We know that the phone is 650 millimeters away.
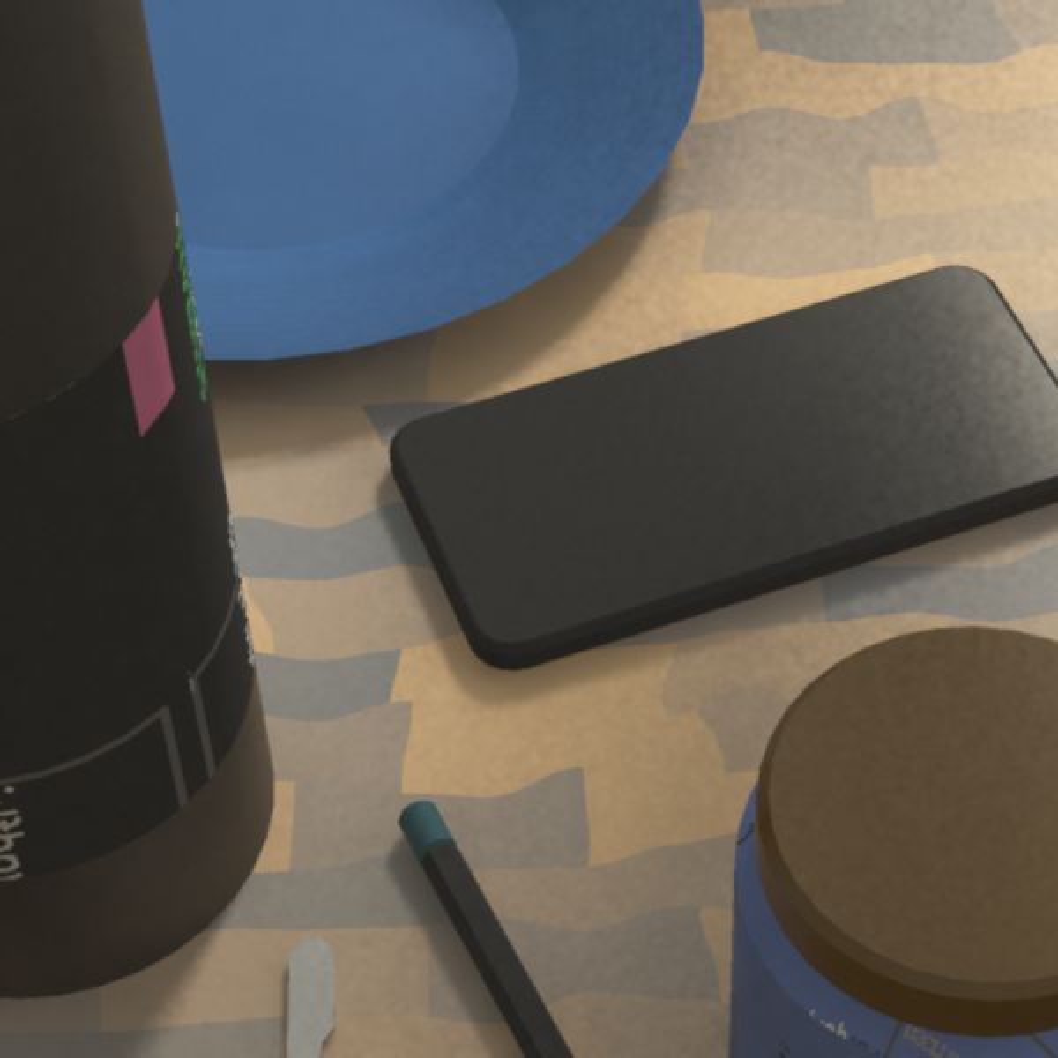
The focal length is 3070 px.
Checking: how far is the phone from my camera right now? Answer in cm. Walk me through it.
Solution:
Depth ≈ 65.0 cm (given)
So the depth is 65.0 cm.
